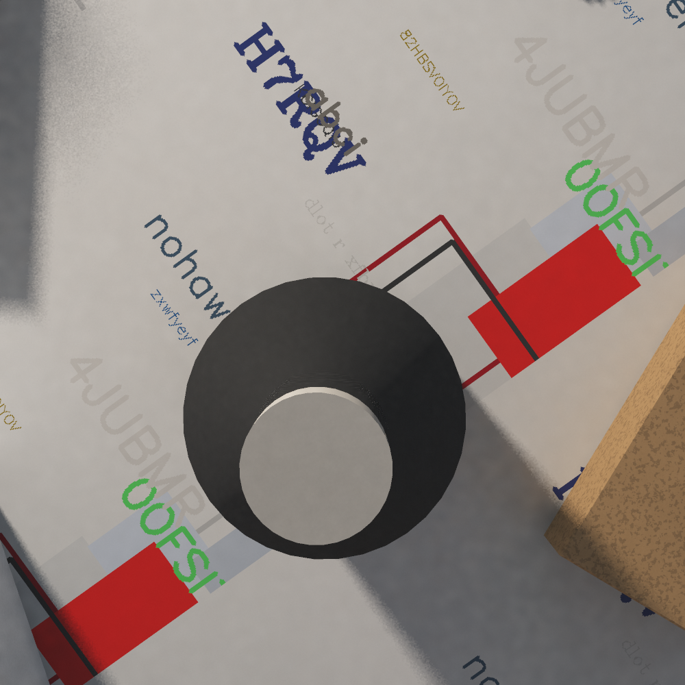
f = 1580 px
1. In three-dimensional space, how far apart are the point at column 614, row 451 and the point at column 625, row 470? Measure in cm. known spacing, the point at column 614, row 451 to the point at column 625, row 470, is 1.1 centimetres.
1.1 centimetres.
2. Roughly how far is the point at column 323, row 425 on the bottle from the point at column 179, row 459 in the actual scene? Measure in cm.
~24.3 centimetres.
